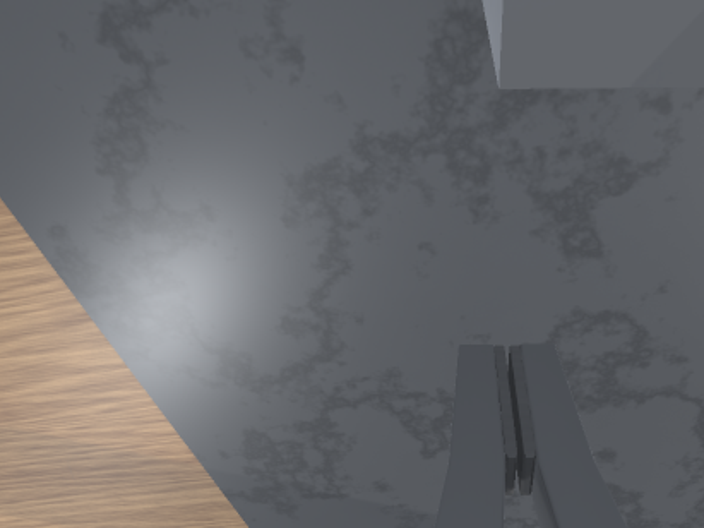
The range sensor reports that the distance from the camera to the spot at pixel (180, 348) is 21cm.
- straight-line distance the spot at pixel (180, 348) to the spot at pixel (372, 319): 6cm
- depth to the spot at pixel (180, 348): 21cm
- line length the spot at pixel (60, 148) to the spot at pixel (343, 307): 9cm
